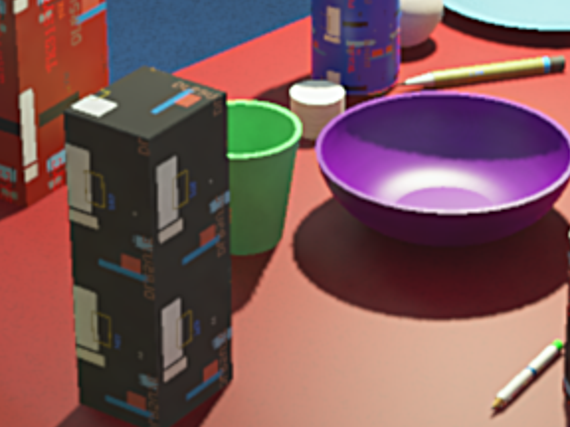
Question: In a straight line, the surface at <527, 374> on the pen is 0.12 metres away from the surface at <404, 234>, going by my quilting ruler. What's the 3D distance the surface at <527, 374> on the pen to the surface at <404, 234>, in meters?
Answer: 0.12 metres

